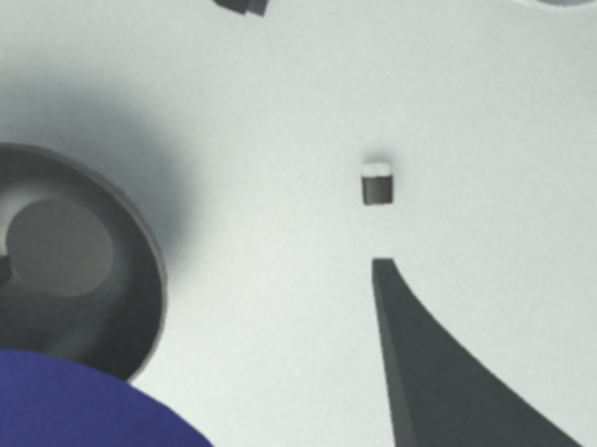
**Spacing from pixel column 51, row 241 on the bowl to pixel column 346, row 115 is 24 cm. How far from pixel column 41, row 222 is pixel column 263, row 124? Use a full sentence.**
Measured in 3D, the distance from pixel column 263, row 124 to pixel column 41, row 222 is 18 cm.

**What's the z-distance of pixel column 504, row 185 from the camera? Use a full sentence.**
The distance between the lens and pixel column 504, row 185 is 41 cm.

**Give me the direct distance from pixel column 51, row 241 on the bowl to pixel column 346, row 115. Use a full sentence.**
From pixel column 51, row 241 on the bowl to pixel column 346, row 115 it is 24 cm.

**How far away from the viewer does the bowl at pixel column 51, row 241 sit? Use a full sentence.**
The distance between the lens and the bowl at pixel column 51, row 241 is 44 cm.

